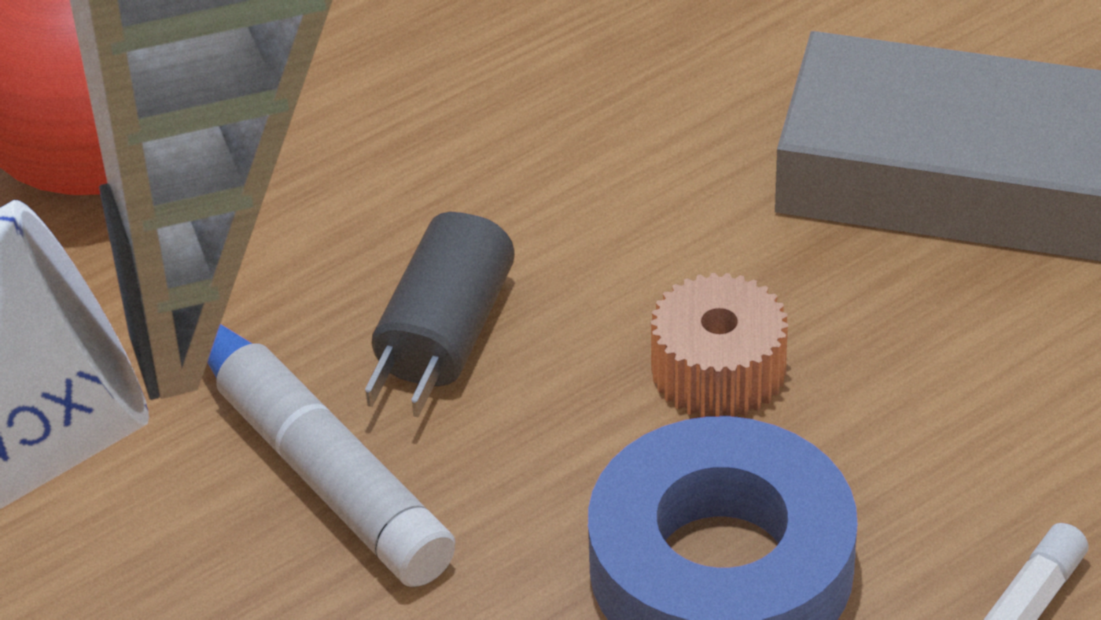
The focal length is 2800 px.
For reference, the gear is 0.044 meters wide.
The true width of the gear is 0.044 meters.
